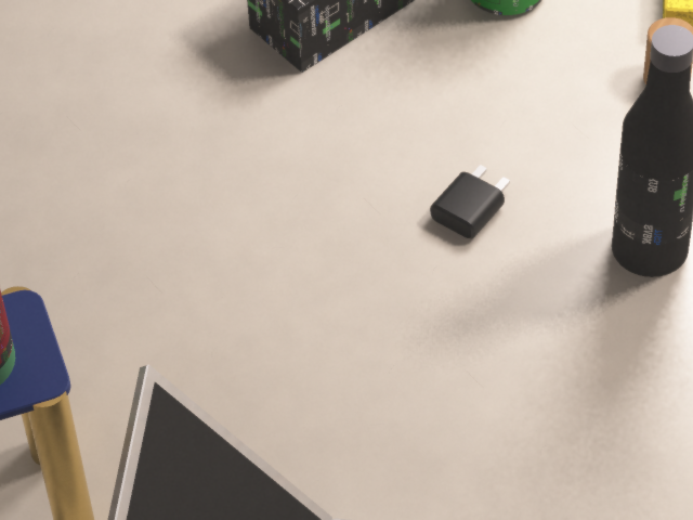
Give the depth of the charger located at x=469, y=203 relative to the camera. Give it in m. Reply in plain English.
Looks like 1.84 m.
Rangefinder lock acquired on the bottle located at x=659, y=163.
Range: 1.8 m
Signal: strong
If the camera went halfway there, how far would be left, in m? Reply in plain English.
That would be 0.9 m.
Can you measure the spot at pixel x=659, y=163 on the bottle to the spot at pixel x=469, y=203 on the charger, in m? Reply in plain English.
Straight line: 0.2 m.
